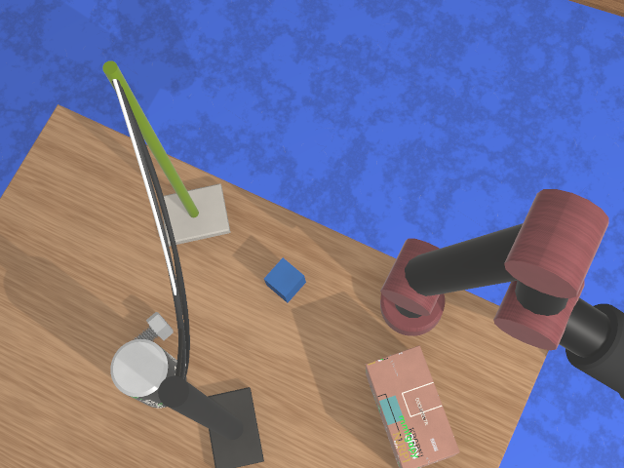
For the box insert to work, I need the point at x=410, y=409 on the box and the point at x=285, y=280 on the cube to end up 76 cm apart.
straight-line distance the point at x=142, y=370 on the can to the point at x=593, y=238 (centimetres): 55
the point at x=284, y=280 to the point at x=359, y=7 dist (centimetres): 120
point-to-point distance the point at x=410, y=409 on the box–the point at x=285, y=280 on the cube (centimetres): 23
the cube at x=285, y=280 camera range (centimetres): 115
